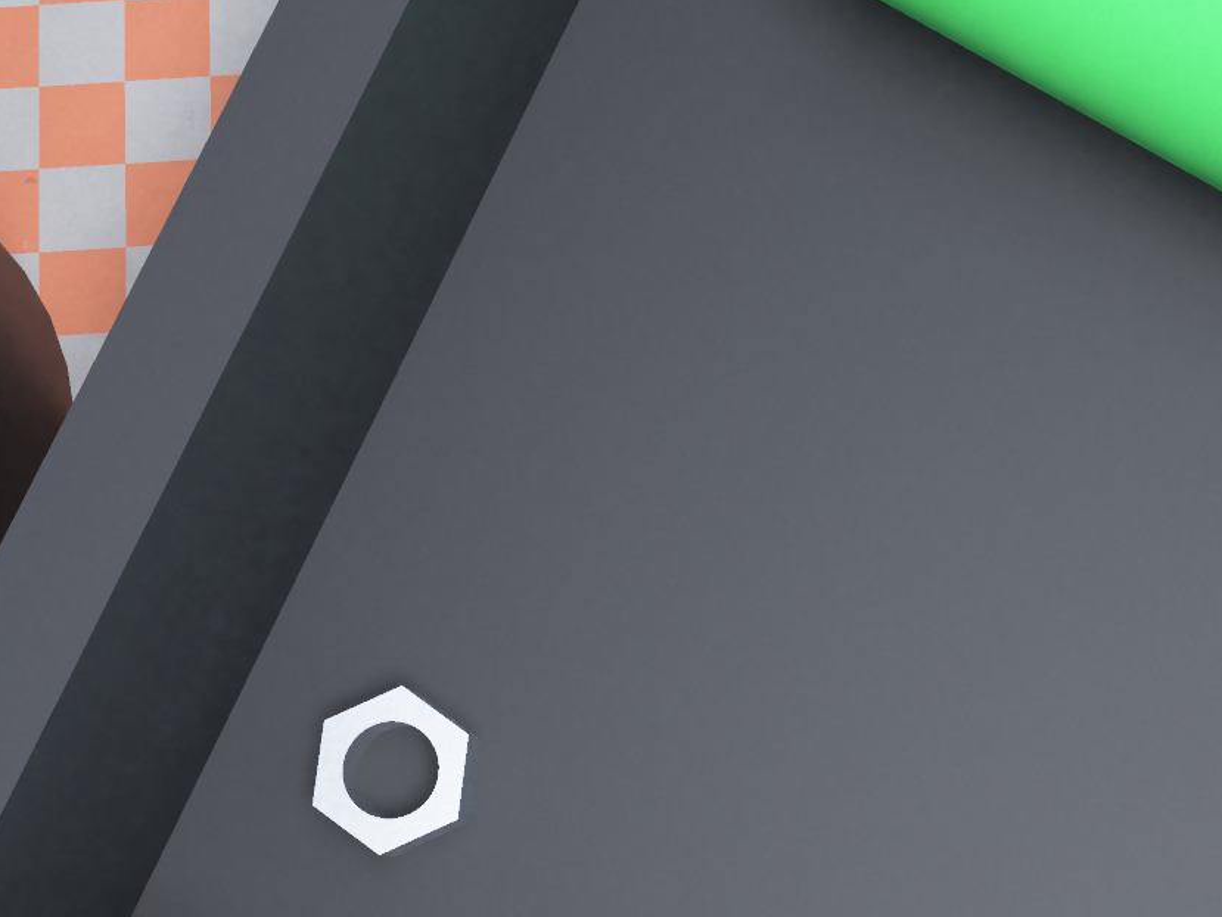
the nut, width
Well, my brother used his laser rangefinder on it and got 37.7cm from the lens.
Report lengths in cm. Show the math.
Distance = 37.7 cm (from the question)
Edge pixels: (318, 760), (473, 781)
Size in the image = √((473 - 318)² + (781 - 760)²) = 156 px
Focal length ≈ 2860 px
Physical size = distance · size in the image / focal length = 37.7 · 156 / 2860 = 2.1 cm
